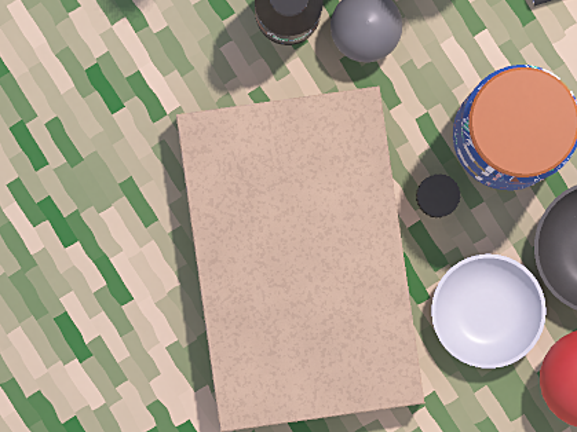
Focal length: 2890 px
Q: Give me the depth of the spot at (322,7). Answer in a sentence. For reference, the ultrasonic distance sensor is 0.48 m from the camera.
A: The depth of the spot at (322,7) is 2.3 m.
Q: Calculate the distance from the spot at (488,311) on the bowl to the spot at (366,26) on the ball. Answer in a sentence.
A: The vector from the spot at (488,311) on the bowl to the spot at (366,26) on the ball has a length of 0.25 m.
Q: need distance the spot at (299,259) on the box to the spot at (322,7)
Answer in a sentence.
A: From the spot at (299,259) on the box to the spot at (322,7) it is 0.21 m.
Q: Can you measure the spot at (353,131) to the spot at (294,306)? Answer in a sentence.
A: Measured in 3D, the distance from the spot at (353,131) to the spot at (294,306) is 0.14 m.
